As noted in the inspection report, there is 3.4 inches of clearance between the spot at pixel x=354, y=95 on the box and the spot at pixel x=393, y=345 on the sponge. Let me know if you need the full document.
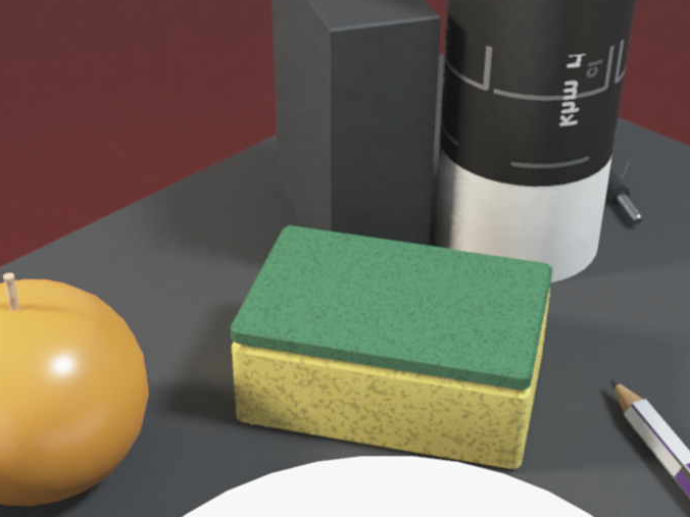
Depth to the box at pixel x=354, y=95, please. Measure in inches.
14.4 inches
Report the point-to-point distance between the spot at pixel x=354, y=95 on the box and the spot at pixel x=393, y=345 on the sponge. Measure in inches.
3.4 inches
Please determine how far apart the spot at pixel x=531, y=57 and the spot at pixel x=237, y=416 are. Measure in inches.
5.4 inches
